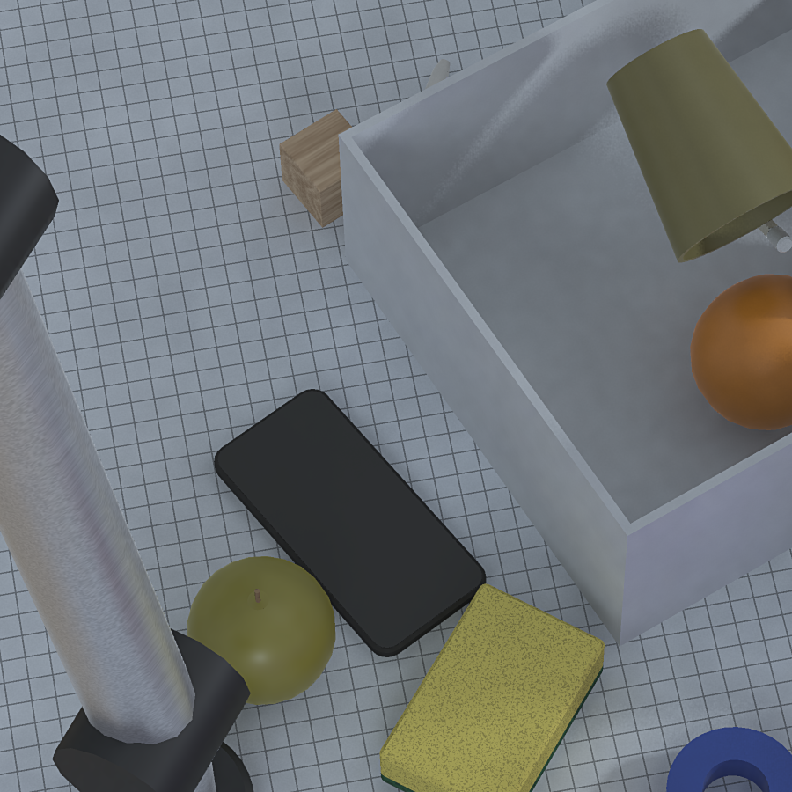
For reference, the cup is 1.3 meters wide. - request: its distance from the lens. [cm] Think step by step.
1.3 meters can't be right, so I'll go by the picture.
Physical span ≈ 6.5 cm
Edges: (641, 173), (760, 107)
Apparent span = √((760 - 641)² + (173 - 107)²) = 136 px
Focal length ≈ 3910 px
Distance from the camera = focal length × physical span / apparent span = 3910 × 6.5 / 136 = 186.9 cm
